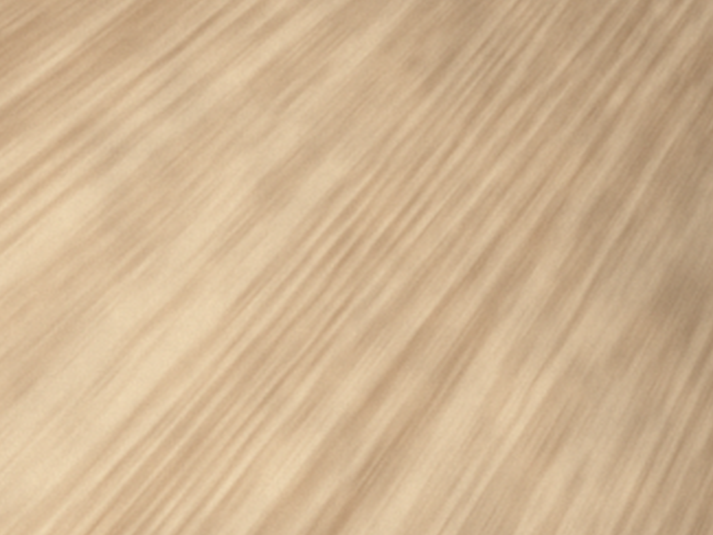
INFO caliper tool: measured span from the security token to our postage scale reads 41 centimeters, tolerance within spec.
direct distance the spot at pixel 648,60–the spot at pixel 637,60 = 1.1 centimeters
